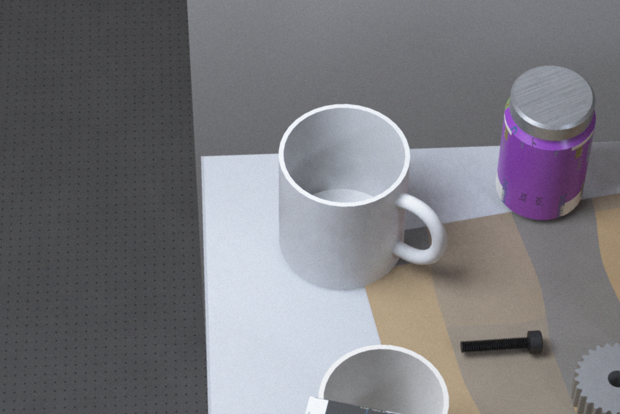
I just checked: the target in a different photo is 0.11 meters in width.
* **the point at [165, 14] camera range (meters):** 2.46
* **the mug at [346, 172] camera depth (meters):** 1.45
